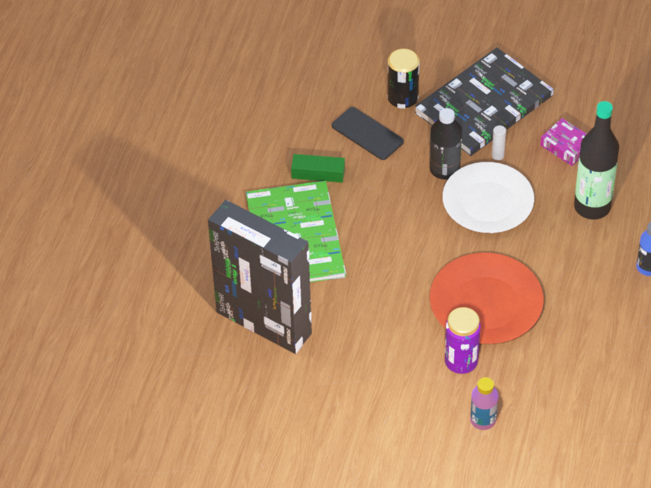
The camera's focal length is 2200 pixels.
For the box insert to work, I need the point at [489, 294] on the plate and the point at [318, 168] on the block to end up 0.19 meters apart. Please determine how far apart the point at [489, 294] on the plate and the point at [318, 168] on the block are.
Approx. 0.46 meters.

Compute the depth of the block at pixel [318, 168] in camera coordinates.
Approx. 4.51 meters.

